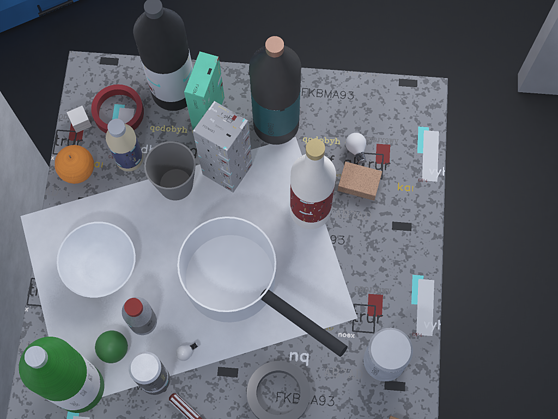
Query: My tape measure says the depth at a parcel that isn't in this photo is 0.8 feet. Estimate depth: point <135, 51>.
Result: 9.6 feet
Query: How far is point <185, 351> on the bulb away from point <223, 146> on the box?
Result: 1.2 feet
